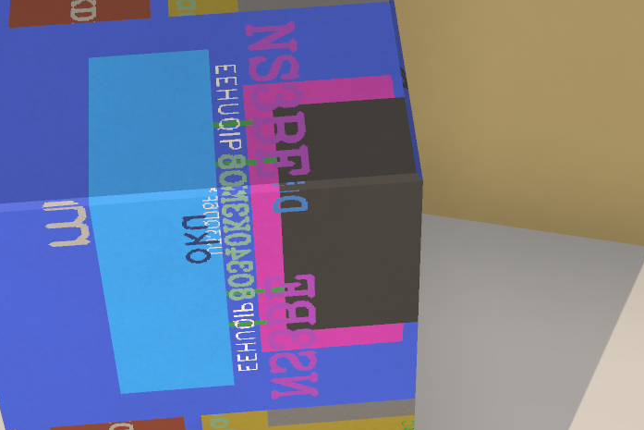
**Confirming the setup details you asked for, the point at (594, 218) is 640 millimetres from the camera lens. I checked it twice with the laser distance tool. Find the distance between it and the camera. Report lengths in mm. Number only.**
640

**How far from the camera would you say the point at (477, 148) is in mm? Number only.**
625

